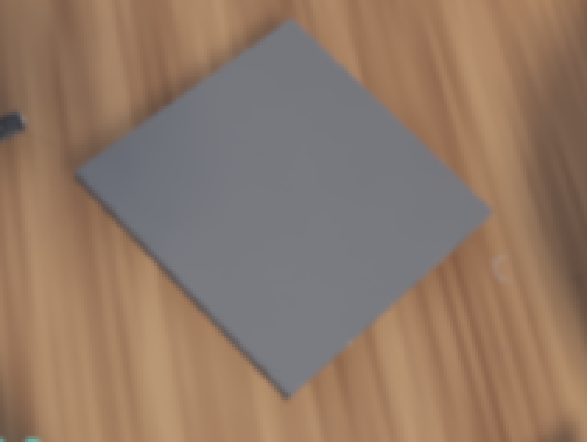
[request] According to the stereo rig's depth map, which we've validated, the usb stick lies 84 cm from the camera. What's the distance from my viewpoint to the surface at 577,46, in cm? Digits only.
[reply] 23.1
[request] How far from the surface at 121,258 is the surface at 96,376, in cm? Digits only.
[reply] 2
